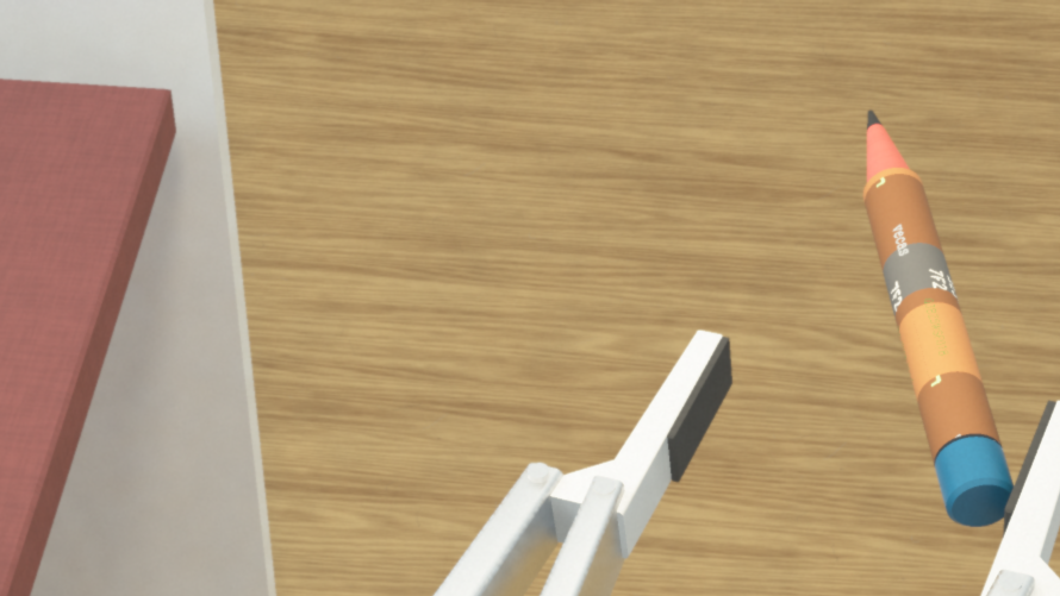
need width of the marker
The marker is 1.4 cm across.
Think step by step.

Real size ≈ 1.4 cm, as given
Answer: 1.4 cm
